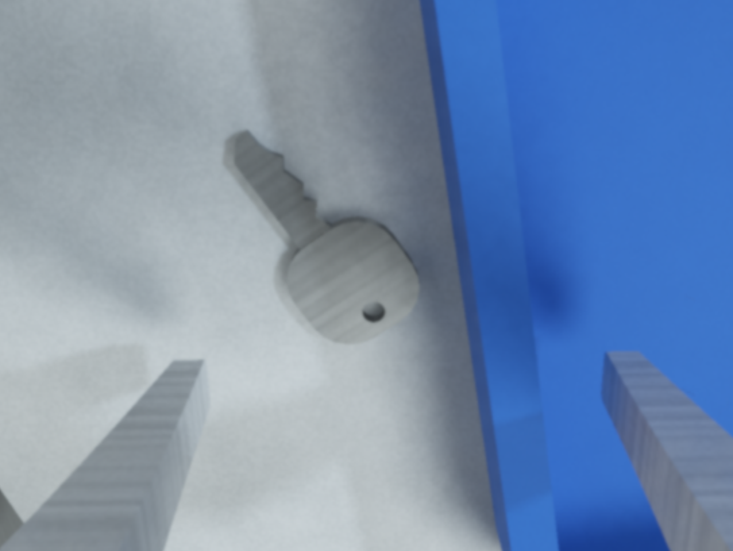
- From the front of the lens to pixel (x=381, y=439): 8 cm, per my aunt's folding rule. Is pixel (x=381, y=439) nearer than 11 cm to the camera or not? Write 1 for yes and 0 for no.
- 1
